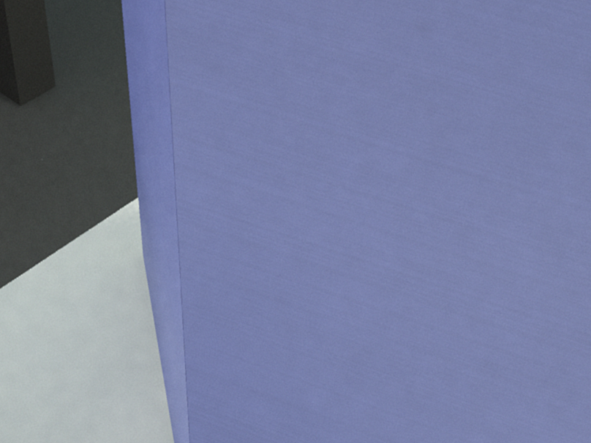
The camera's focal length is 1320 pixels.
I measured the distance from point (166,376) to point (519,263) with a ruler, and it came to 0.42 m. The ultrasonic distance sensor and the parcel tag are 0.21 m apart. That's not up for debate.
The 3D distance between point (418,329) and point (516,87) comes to 0.14 m.
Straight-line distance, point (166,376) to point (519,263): 0.42 m.
